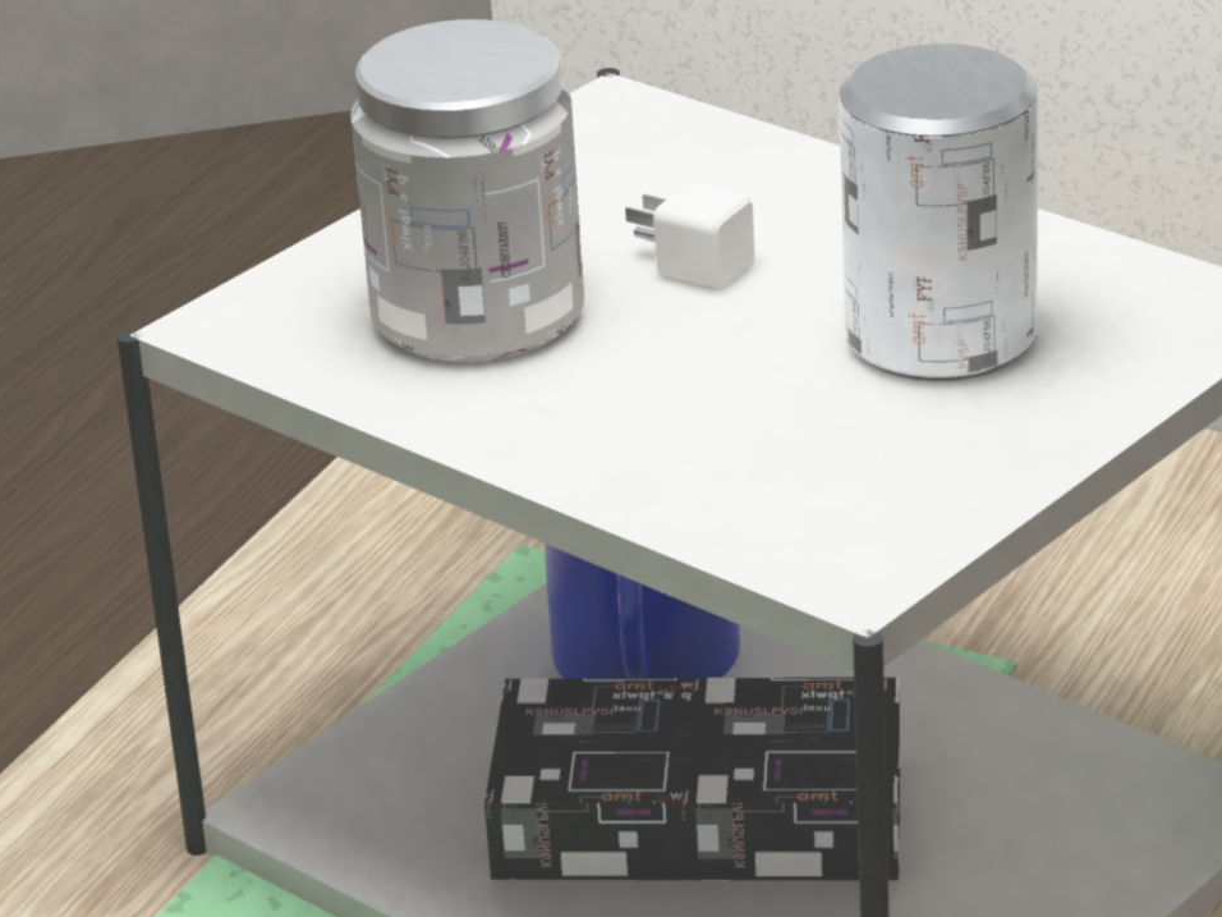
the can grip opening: 7 cm
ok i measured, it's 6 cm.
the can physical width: 6 cm
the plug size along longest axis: 4 cm
